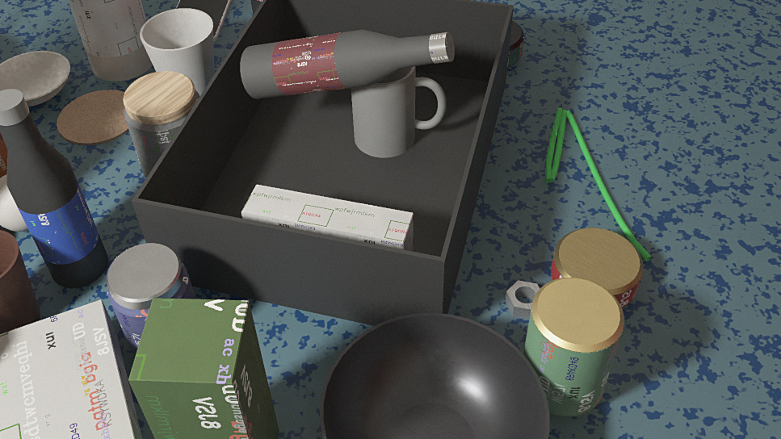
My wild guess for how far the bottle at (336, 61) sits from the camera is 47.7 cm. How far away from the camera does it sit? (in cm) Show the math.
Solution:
Real size ≈ 23.6 cm
Edges: (240, 73), (453, 46)
Size in the image = √((453 − 240)² + (73 − 46)²) = 215 px
Focal length ≈ 820 px
Depth = focal length × real size ÷ size in the image = 820 × 23.6 ÷ 215 = 90.0 cm
